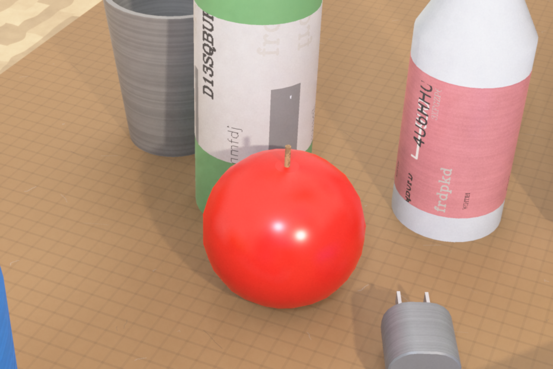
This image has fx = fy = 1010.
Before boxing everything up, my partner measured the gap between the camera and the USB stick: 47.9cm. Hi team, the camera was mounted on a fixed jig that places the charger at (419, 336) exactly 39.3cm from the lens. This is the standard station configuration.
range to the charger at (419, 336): 39.3cm
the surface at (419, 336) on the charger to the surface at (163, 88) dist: 19.2cm
